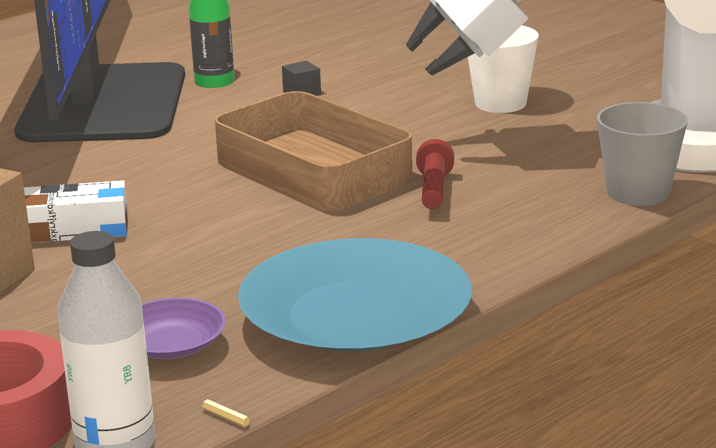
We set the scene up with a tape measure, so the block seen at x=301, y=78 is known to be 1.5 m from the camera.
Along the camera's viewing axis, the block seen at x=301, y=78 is 1.5 m out.
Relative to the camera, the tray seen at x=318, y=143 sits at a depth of 1.4 m.
